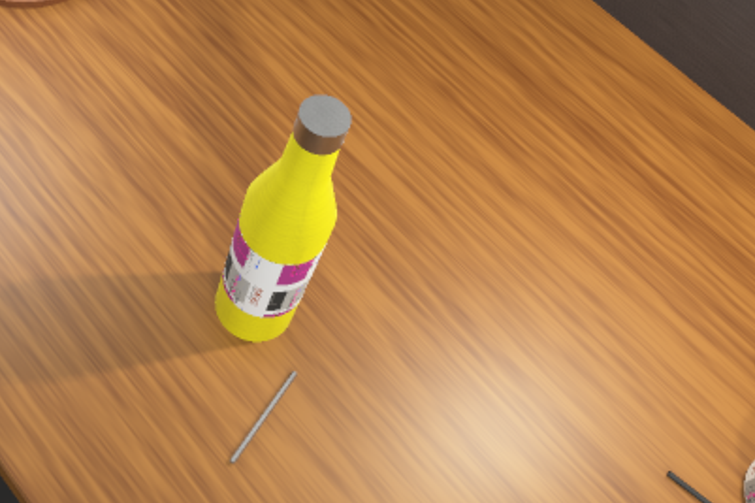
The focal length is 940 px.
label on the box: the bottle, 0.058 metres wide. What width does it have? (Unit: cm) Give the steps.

Actual size = 5.8 cm (from the question)
No estimate is needed, so the answer is 5.8 cm.
